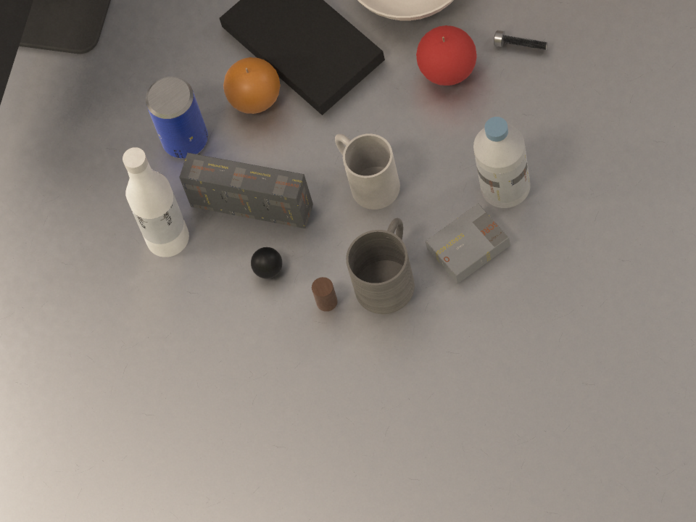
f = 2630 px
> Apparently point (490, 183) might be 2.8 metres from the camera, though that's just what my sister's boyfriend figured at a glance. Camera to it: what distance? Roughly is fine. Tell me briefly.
Approximately 3.5 metres.
